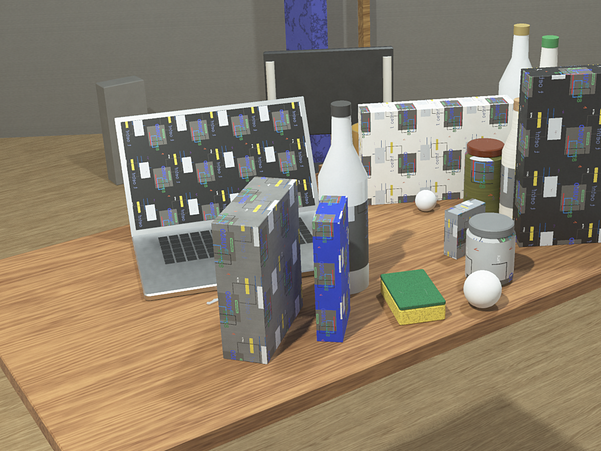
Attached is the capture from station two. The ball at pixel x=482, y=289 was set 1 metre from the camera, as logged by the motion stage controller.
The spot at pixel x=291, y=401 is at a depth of 0.89 metres.
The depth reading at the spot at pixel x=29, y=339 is 1 metre.
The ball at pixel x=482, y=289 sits 1 metre from the camera.
